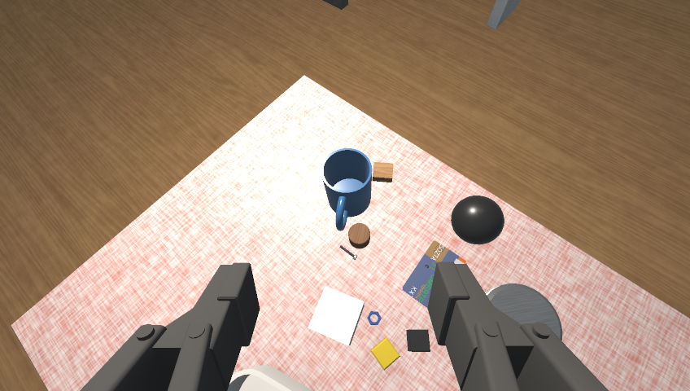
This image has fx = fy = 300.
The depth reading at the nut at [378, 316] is 39.4 cm.
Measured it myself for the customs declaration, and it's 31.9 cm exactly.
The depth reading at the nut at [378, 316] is 31.9 cm.
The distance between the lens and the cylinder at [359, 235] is 34.3 cm.
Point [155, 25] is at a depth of 155 cm.
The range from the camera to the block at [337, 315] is 29 cm.
